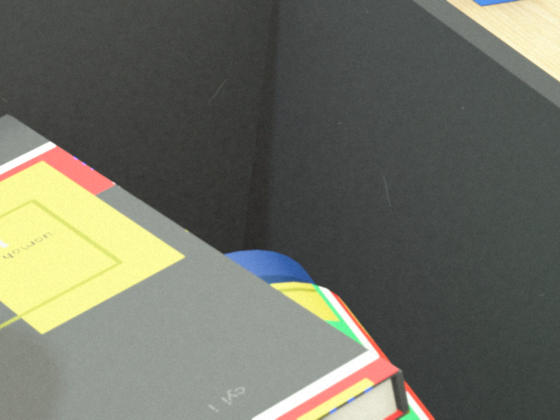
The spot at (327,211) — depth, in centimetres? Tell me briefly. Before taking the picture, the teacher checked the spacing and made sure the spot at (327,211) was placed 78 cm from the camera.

The spot at (327,211) has a depth from the camera of 78 cm.

